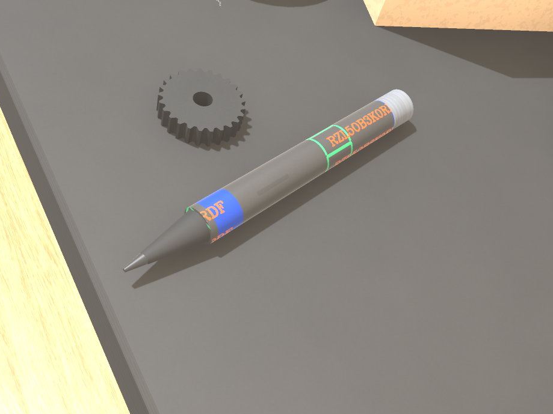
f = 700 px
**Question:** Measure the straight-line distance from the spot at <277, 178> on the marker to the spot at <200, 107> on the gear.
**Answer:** 4.1 cm.

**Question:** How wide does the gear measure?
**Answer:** 2.9 cm.

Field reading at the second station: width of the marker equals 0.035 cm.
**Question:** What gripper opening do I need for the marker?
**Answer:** It looks closer to 1.3 cm, so I'd double-check that 0.035 cm.

